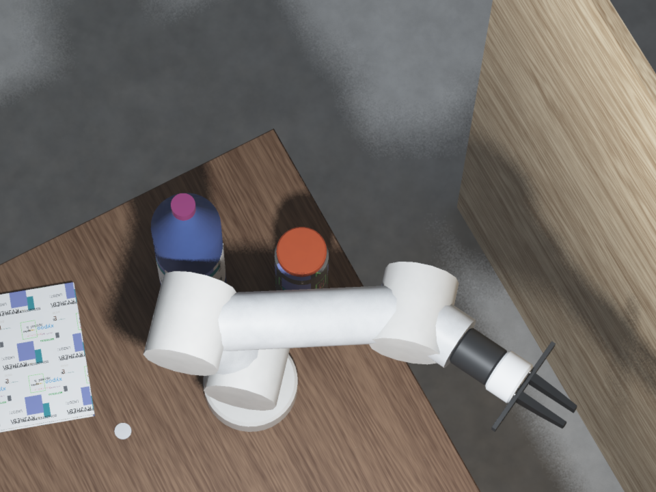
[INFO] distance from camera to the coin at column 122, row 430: 3.27 m
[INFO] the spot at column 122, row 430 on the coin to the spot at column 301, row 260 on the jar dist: 0.33 m
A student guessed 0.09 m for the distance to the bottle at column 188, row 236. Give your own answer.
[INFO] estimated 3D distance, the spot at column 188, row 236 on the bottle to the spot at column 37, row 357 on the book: 0.34 m
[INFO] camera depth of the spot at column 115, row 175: 4.25 m
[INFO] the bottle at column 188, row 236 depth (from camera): 3.08 m
